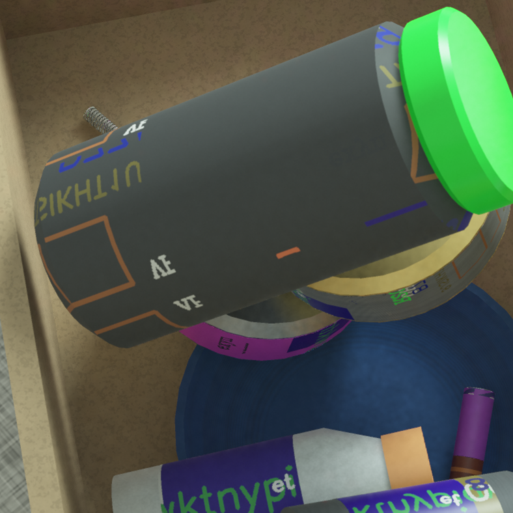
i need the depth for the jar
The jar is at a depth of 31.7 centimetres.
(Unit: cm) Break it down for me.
Depth ~ 31.7 cm (given)
There's nothing to calculate: the depth is 31.7 cm.
